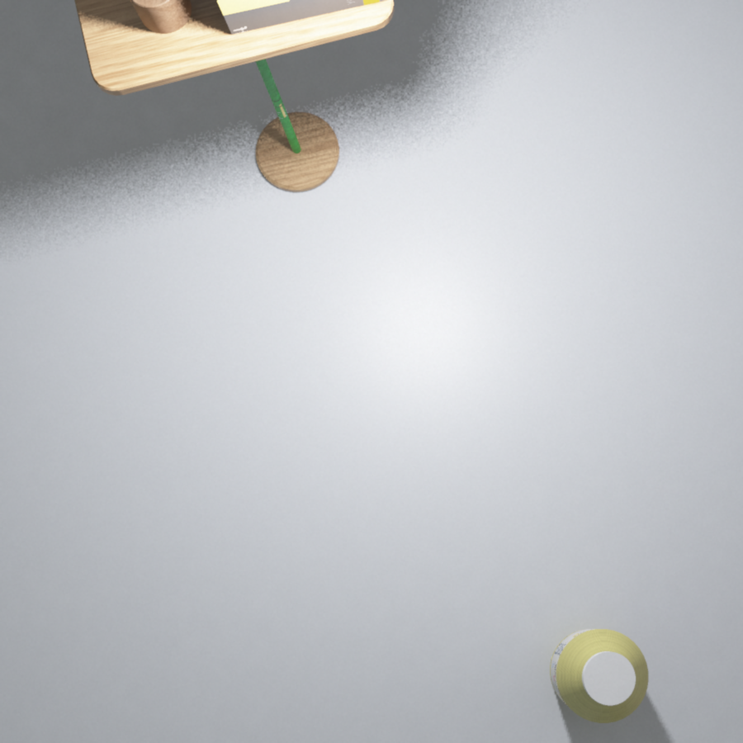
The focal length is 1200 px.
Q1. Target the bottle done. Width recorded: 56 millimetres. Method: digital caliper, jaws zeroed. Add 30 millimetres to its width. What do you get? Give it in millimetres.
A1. 86 millimetres

